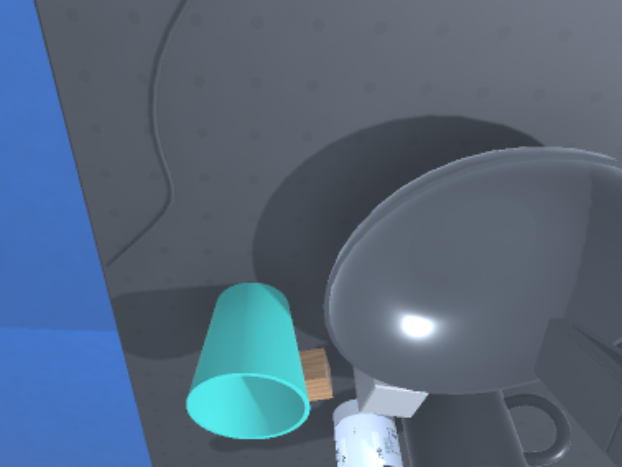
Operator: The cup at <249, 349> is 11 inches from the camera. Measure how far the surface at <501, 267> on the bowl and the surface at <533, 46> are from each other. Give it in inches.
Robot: It comes to 5.2 inches.
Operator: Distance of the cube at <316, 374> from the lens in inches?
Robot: It's 14.3 inches away.
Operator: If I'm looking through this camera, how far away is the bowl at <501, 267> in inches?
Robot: 13 inches from the camera.
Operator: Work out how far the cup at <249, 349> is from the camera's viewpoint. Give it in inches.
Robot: 11 inches from the camera.
